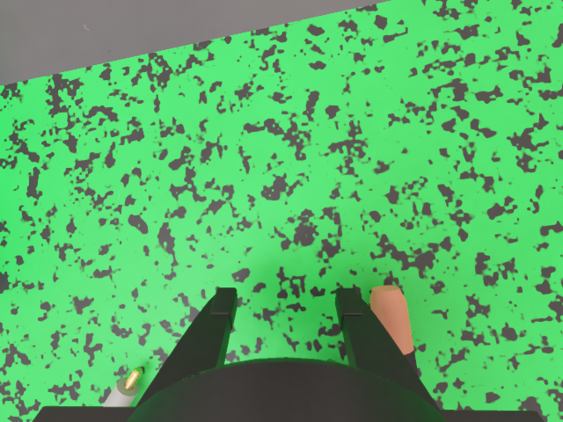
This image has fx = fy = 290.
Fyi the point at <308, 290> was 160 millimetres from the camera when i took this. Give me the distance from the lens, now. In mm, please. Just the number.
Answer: 160
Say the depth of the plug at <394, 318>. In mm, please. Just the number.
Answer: 137
